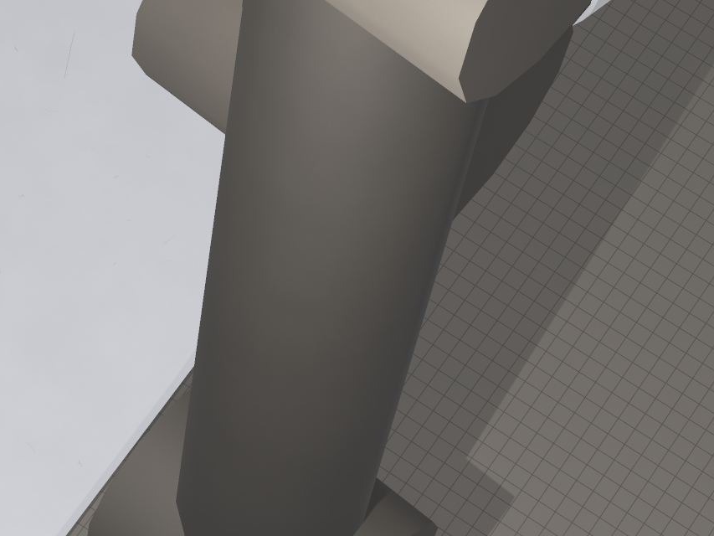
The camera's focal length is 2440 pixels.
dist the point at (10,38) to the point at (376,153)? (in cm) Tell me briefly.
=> 159.5 cm
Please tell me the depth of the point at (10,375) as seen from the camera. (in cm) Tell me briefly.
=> The depth is 206.1 cm.
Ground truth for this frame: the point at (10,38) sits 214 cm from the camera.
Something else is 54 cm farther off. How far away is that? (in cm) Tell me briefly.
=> That comes to 268 cm.
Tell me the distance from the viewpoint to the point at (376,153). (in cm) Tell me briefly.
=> The depth is 61.8 cm.
